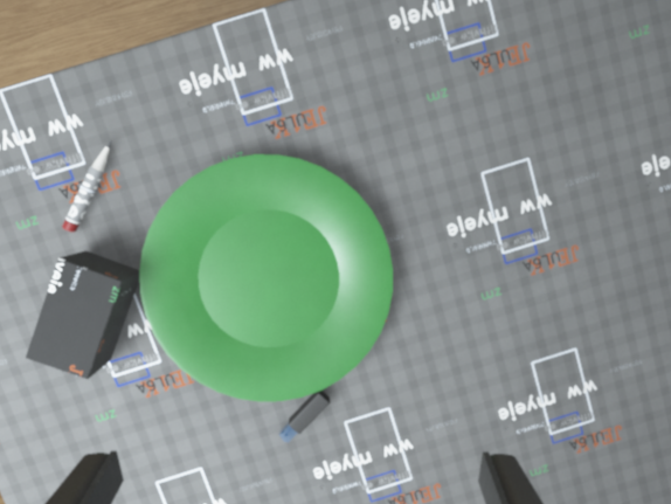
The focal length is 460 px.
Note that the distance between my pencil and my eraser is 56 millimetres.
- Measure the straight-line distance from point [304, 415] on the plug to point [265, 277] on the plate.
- 133 millimetres
